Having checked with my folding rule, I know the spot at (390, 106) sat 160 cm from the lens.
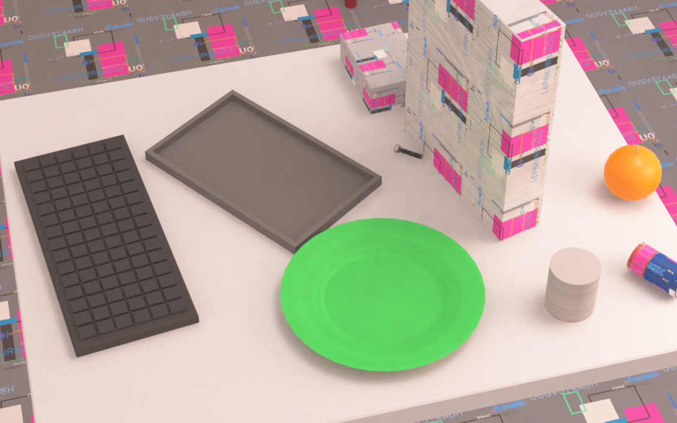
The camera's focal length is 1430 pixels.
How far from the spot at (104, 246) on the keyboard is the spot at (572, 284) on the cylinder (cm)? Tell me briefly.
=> I get 47 cm.
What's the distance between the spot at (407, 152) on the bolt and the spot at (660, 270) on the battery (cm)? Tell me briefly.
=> It comes to 31 cm.
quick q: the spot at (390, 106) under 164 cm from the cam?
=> yep
